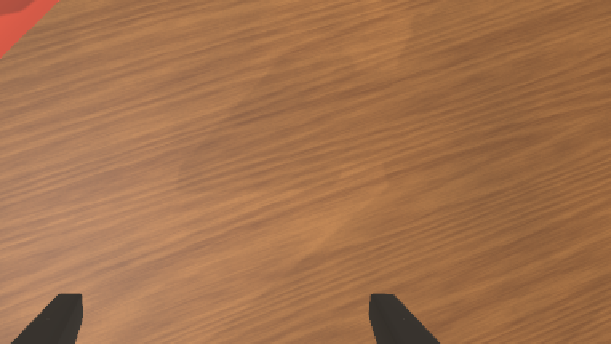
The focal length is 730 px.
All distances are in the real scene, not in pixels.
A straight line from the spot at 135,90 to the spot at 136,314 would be 67 mm long.
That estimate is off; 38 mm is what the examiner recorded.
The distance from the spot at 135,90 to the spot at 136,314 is 38 mm.
